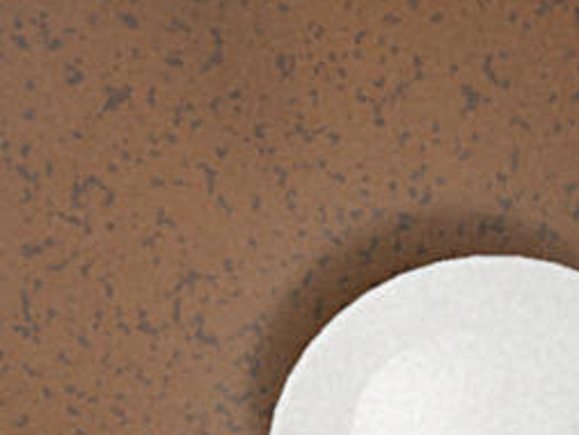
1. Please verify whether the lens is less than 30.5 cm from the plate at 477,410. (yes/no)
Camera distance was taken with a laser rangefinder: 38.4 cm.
no
